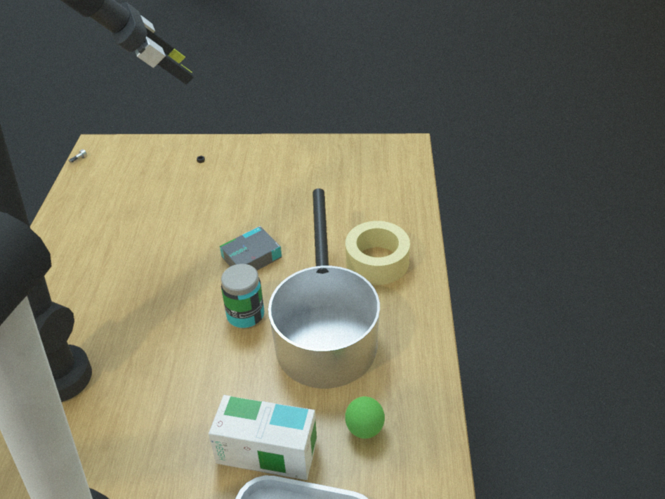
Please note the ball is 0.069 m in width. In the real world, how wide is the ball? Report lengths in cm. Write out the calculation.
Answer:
Actual size = 6.9 cm (from the question)
Answer: 6.9 cm
